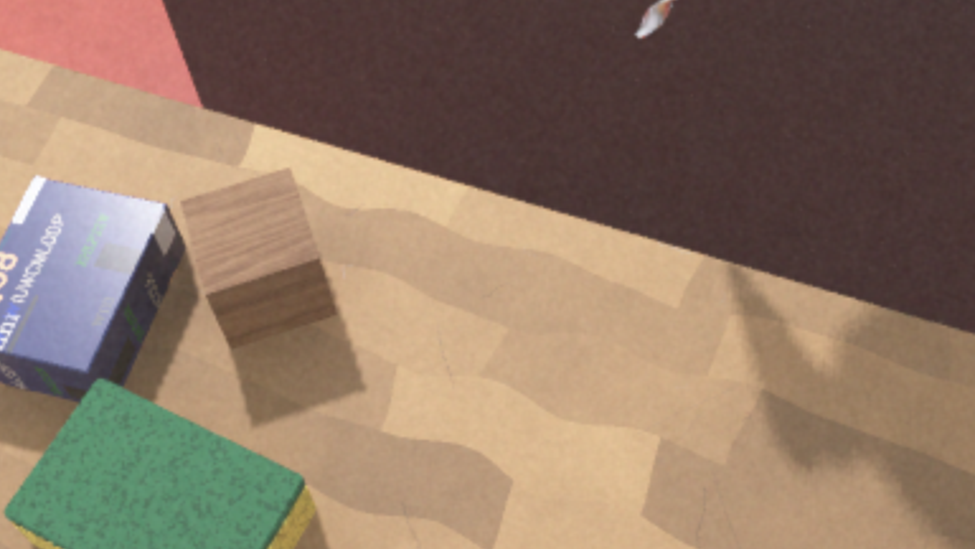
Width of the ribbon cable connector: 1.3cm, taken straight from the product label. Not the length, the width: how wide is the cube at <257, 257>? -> 4.7cm.
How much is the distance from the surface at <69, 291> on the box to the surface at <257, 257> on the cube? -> 8.1cm.
